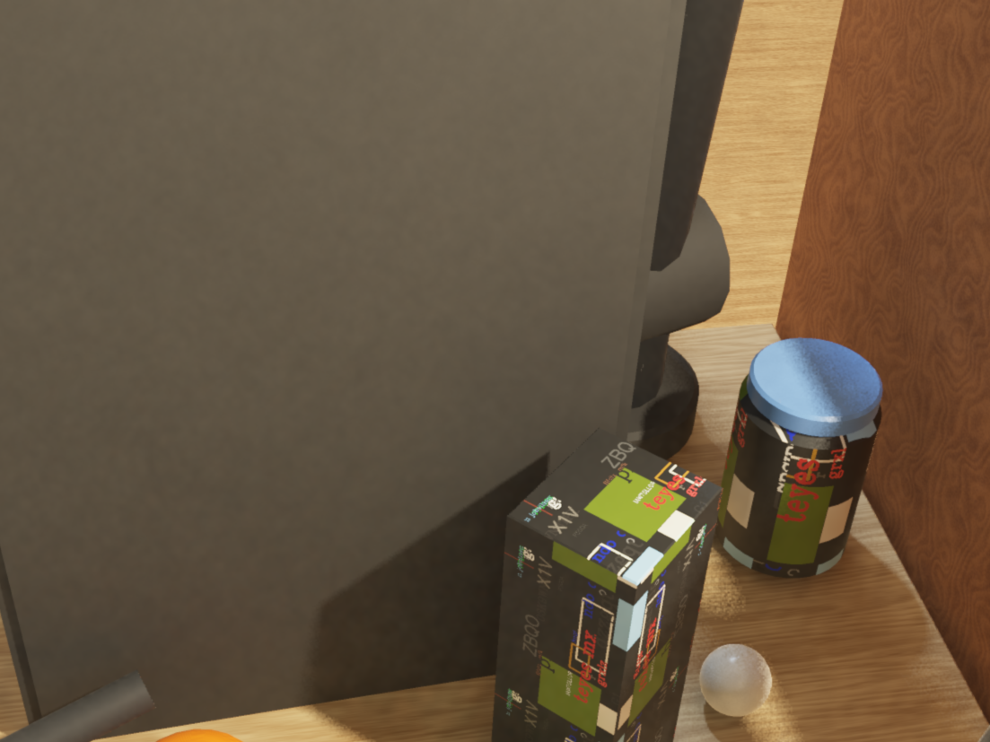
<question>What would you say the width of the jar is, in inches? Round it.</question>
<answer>Approx. 3 in</answer>
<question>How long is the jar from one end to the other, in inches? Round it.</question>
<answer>Approx. 6 in</answer>
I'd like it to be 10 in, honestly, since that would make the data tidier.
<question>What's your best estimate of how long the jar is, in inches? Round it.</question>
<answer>Approx. 6 in</answer>
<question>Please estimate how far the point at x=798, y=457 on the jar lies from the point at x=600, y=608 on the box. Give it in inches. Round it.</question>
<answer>Approx. 9 in</answer>
